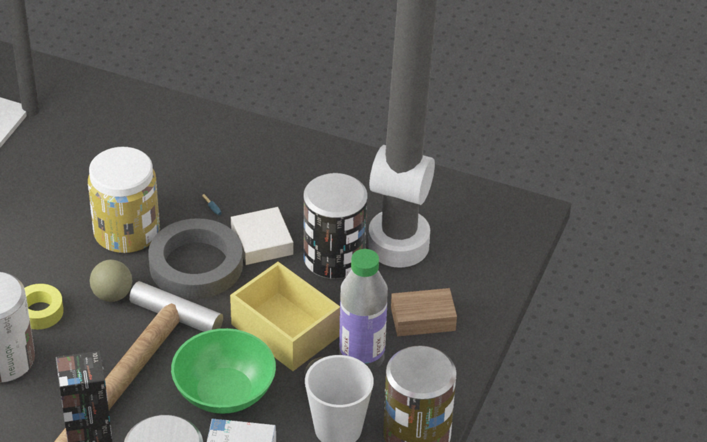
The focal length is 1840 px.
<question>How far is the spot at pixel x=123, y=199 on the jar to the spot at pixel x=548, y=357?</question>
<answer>1.03 metres</answer>
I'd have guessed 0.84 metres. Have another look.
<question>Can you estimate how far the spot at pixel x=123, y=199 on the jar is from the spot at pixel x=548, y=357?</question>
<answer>1.03 metres</answer>
